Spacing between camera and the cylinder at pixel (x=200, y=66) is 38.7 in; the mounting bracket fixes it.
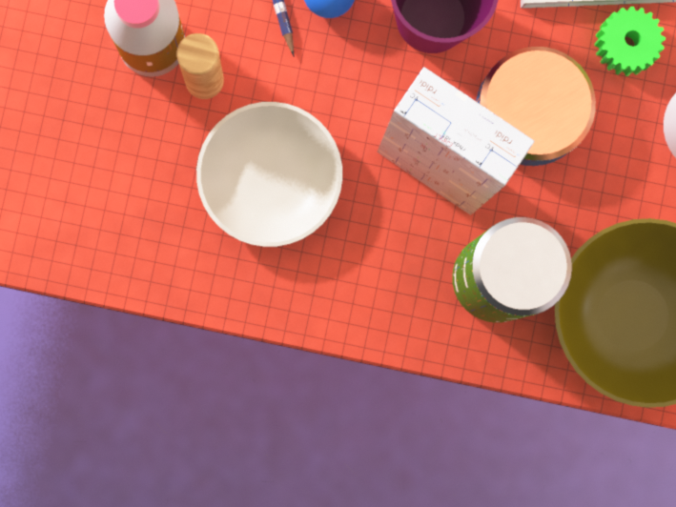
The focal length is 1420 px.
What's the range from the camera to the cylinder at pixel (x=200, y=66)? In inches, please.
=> 38.7 in
